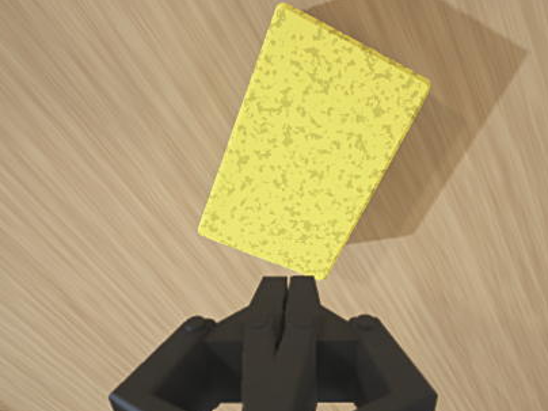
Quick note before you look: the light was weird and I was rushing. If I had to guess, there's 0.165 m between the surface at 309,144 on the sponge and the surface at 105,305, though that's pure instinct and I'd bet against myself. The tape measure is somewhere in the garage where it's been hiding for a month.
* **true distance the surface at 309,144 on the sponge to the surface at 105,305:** 0.17 m.
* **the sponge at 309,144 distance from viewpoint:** 0.151 m.
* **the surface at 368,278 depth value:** 0.213 m.
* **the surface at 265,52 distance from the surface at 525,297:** 0.212 m.
